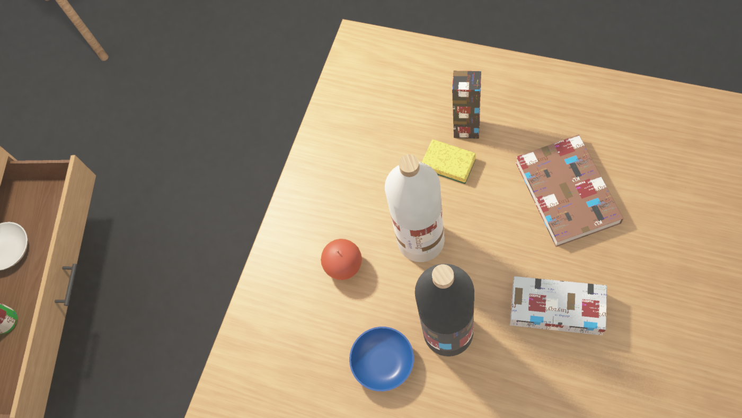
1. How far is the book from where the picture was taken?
Looks like 136.1 centimetres.
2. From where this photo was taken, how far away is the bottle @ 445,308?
Approximately 106.3 centimetres.
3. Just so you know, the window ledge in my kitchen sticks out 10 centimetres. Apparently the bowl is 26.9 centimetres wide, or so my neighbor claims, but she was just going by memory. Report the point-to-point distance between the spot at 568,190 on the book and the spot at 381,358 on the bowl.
My estimate is 45.7 centimetres.
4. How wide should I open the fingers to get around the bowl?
Something like 11.1 centimetres.
